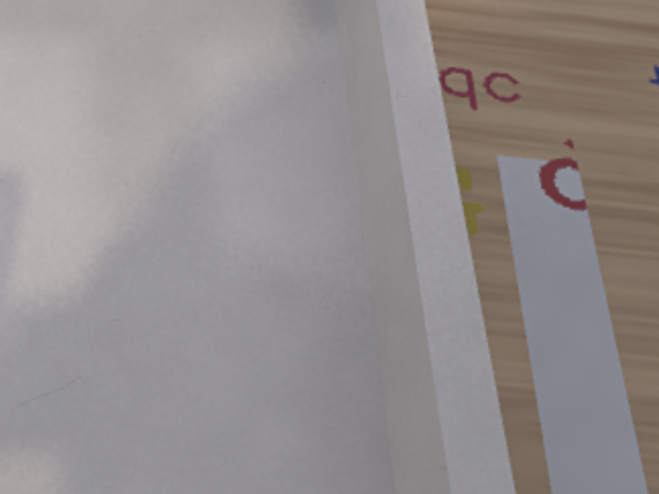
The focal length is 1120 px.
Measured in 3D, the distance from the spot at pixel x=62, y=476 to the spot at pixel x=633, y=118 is 12.3 cm.
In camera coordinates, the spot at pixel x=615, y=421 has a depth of 17.2 cm.
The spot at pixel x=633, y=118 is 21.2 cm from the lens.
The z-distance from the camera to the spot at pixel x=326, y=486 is 15.1 cm.
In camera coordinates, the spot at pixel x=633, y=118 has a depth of 21.2 cm.
